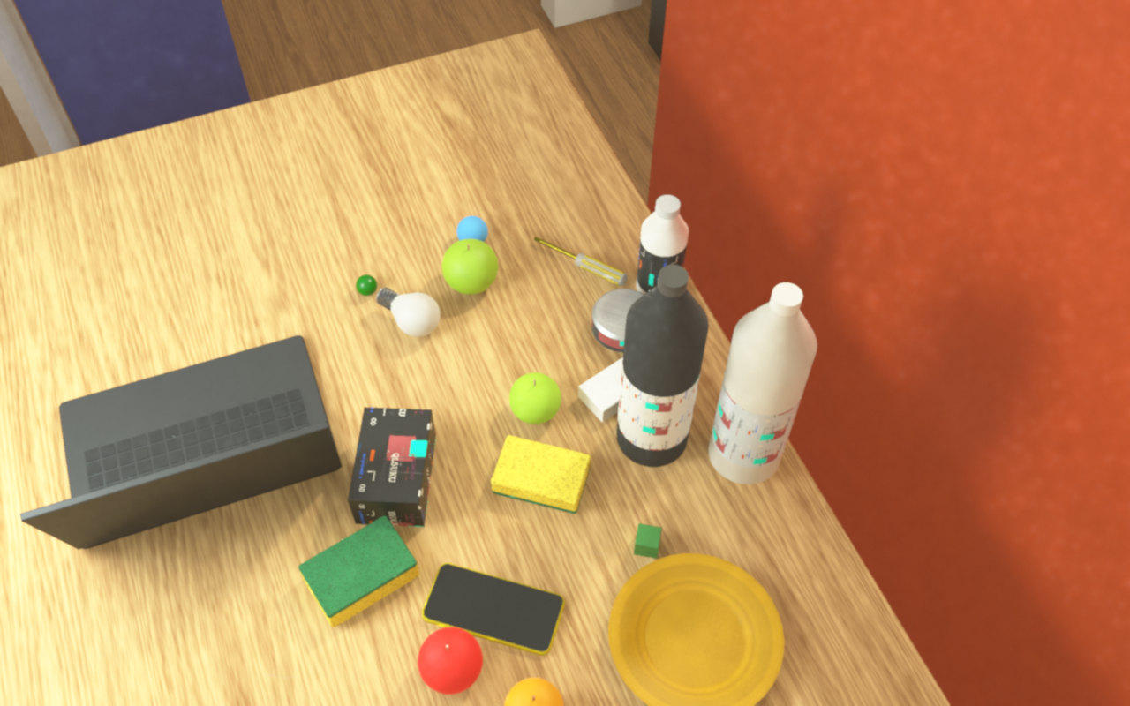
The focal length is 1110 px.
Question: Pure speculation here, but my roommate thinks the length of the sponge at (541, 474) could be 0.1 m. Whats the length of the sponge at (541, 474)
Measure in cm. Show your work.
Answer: Depth: about 130.9 cm
Edges: (498, 463), (584, 485)
Apparent size = sqrt((584 - 498)^2 + (485 - 463)^2) = 89 px
True size = depth * apparent size / focal length = 130.9 * 89 / 1110 = 10.5 cm
